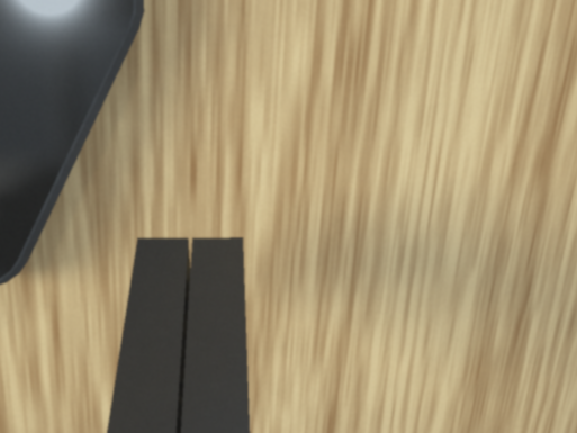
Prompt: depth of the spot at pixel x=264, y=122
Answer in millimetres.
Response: 126 mm

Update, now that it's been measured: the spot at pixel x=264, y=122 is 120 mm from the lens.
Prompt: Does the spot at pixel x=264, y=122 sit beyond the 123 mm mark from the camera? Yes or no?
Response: no

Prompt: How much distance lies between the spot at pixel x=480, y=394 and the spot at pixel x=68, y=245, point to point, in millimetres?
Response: 112 mm

